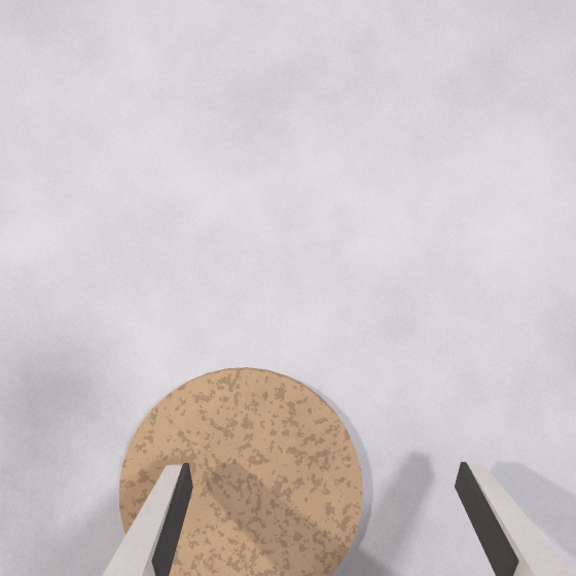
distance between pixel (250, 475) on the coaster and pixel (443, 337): 8.8 centimeters
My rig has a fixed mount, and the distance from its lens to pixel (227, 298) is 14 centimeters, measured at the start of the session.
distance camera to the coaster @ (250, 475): 13.4 centimeters
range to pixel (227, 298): 14 centimeters
